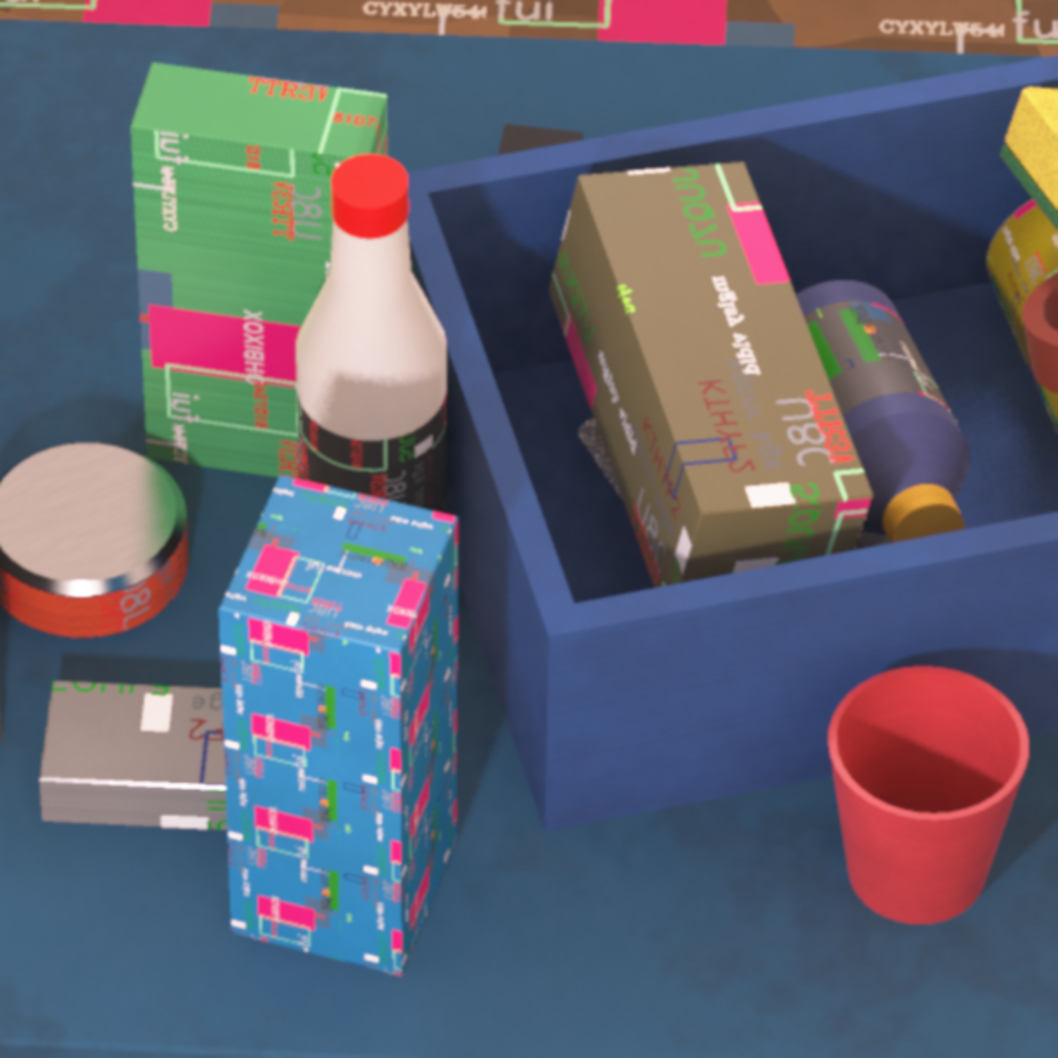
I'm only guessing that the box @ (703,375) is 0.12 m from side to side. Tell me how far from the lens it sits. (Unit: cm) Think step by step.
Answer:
True size ≈ 9.8 cm
Endpoints: (592, 407), (807, 331)
Apparent size = sqrt((807 - 592)^2 + (407 - 331)^2) = 228 px
Focal length ≈ 6160 px
Depth = focal length * true size / apparent size = 6160 * 9.8 / 228 = 264.8 cm
